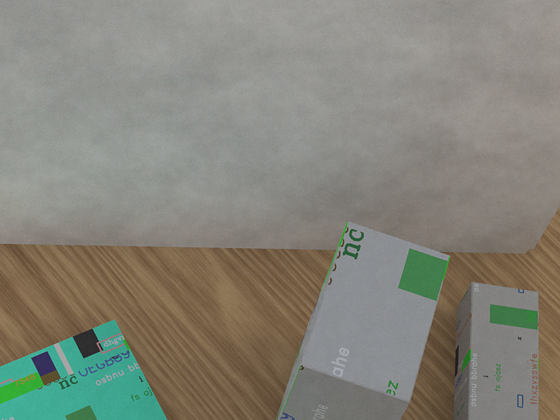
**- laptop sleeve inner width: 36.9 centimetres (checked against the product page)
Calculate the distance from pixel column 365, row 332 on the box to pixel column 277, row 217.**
19.7 centimetres

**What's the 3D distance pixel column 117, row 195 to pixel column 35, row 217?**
6.1 centimetres

